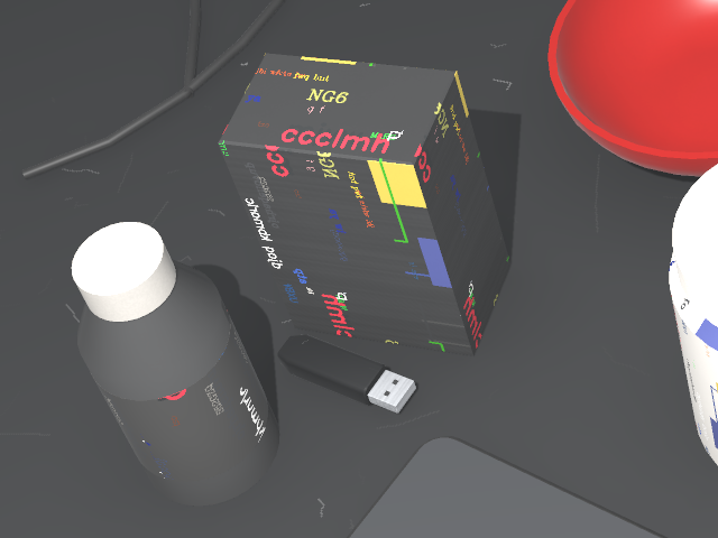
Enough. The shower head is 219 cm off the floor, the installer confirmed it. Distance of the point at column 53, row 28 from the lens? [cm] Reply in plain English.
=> The depth of the point at column 53, row 28 is 87 cm.
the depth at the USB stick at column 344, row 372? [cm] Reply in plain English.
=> The USB stick at column 344, row 372 is at a depth of 70 cm.
